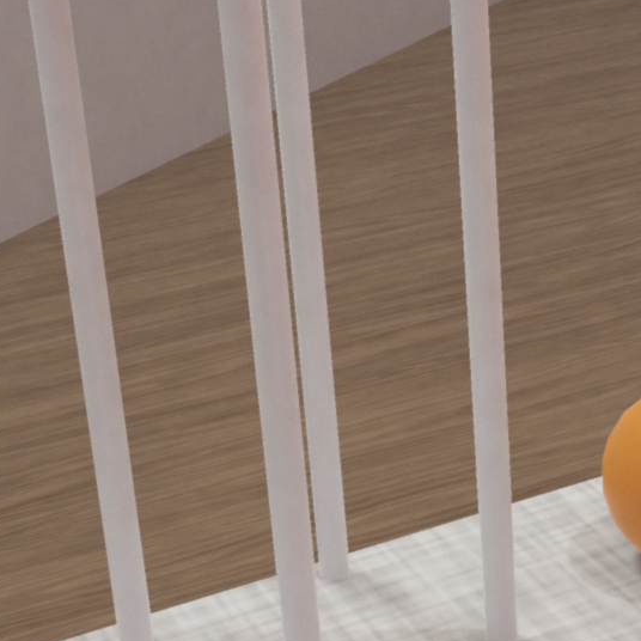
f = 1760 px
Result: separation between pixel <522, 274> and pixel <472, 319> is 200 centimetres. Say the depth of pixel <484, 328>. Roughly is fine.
roughly 46 centimetres

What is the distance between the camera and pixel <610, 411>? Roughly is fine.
roughly 204 centimetres

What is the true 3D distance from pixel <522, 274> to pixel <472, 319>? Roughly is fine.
200 centimetres

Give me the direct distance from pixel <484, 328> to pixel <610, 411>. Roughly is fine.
roughly 161 centimetres

